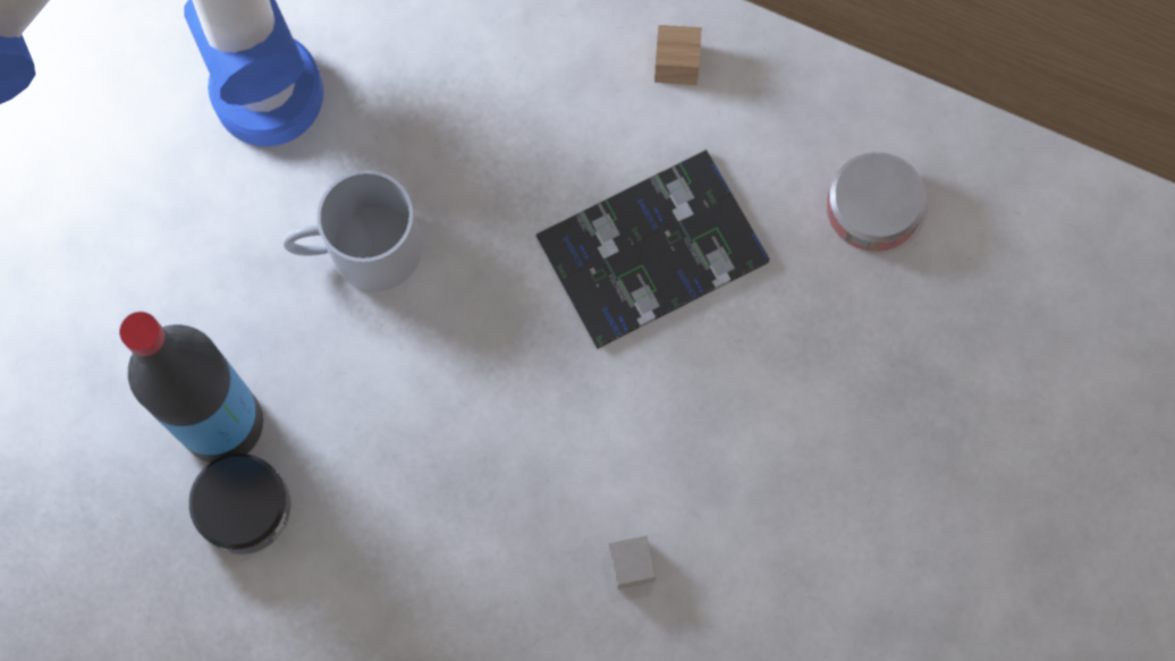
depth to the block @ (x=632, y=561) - 158 centimetres
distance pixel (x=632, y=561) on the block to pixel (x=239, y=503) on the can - 34 centimetres
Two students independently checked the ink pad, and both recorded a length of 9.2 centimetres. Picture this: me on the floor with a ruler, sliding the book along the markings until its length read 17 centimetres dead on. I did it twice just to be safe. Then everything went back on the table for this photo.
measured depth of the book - 163 centimetres
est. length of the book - 17 centimetres
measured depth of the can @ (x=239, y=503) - 156 centimetres
